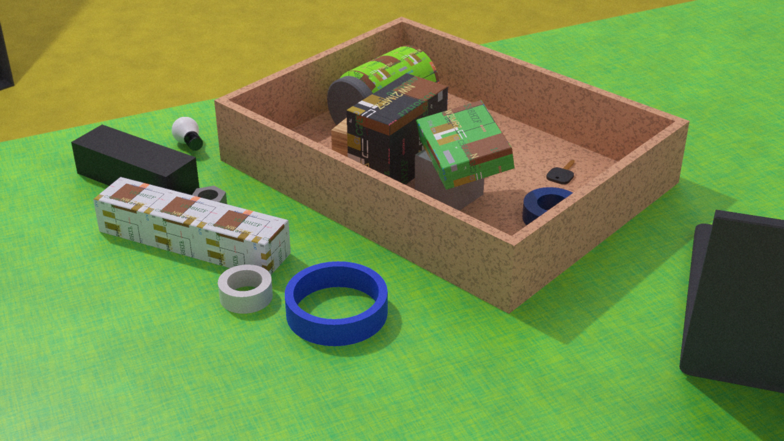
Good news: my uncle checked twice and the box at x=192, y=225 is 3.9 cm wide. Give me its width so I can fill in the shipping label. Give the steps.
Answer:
Real span = 3.9 cm, as given
There's nothing to calculate: the width is 3.9 cm.
